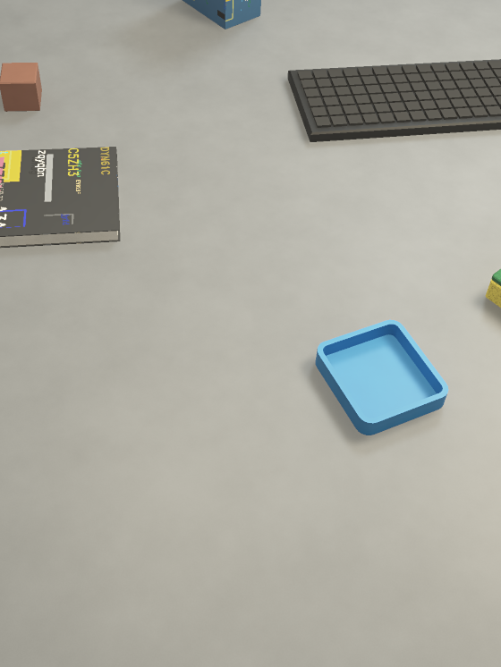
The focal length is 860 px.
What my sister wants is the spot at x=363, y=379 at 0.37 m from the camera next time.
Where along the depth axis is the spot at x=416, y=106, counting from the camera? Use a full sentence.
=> Along the camera's viewing axis, the spot at x=416, y=106 is 0.999 m out.
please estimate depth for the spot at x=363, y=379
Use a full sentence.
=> The spot at x=363, y=379 sits 0.752 m from the camera.
